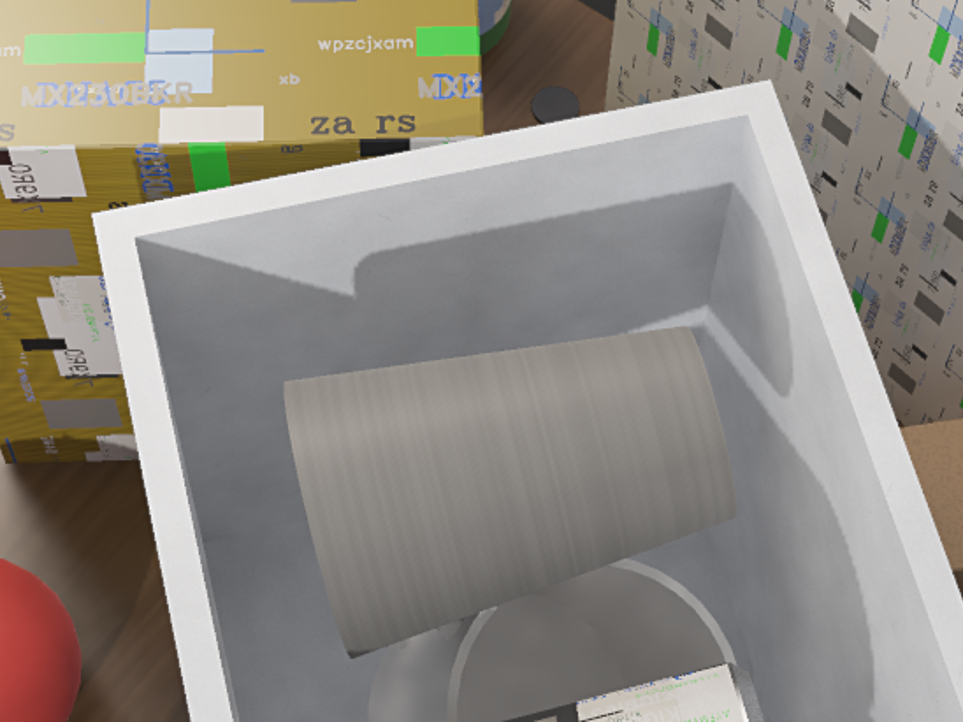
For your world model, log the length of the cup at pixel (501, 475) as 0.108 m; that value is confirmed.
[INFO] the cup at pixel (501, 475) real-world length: 0.108 m
